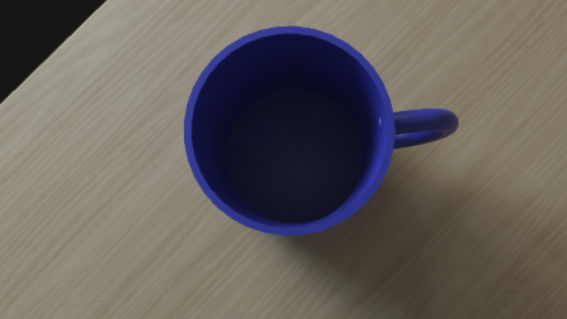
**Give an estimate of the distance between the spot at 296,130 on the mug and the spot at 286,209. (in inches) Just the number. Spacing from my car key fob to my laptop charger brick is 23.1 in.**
1.8

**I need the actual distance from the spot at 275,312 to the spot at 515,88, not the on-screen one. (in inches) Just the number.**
7.4

